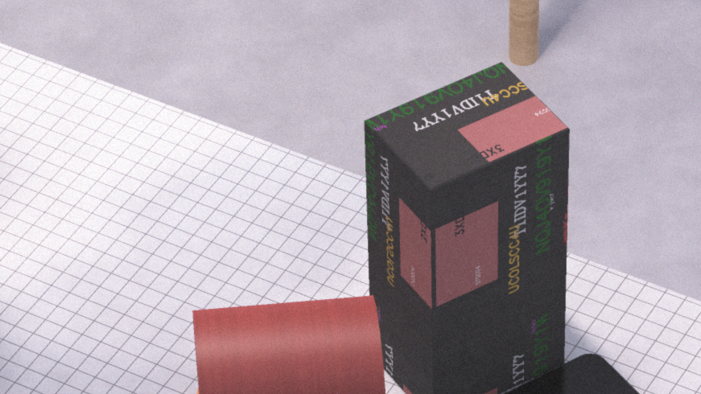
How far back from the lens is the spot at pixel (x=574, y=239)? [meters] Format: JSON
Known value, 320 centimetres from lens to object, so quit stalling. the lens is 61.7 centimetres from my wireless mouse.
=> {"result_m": 3.2}
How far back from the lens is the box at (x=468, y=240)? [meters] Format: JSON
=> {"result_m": 1.89}
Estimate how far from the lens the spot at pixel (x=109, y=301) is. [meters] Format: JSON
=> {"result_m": 2.05}
